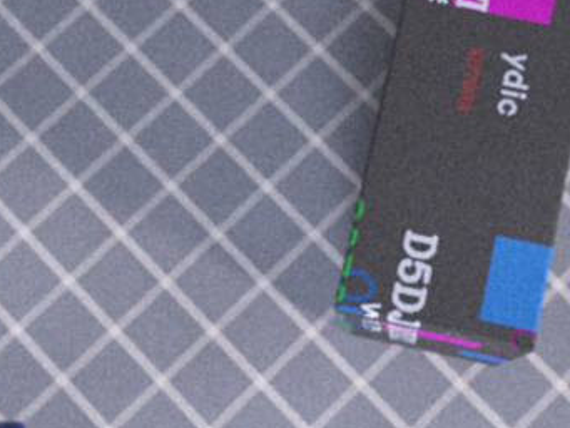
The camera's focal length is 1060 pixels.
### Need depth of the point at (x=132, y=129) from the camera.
Roughly 29.3 cm

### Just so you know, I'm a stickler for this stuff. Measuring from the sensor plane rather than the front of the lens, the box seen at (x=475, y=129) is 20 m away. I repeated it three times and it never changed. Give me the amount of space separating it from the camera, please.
About 20 cm, going by the photo. Is 20 m a typo?

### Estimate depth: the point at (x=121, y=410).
Roughly 28 cm

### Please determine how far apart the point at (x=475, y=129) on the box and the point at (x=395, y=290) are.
Roughly 3.4 cm

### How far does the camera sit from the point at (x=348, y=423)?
Roughly 27.4 cm

